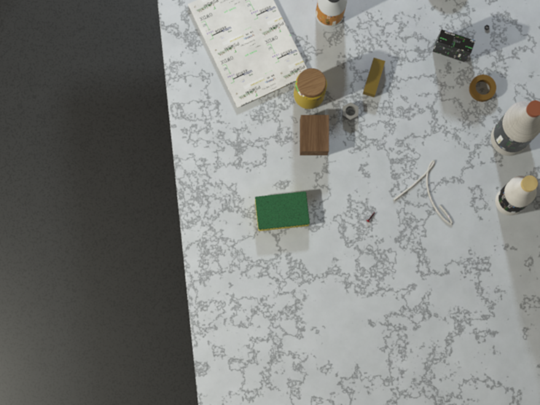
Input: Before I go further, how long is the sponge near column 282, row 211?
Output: 0.11 m
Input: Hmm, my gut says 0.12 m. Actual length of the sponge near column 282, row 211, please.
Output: 0.11 m
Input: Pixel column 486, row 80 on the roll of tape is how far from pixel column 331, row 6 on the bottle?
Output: 0.37 m
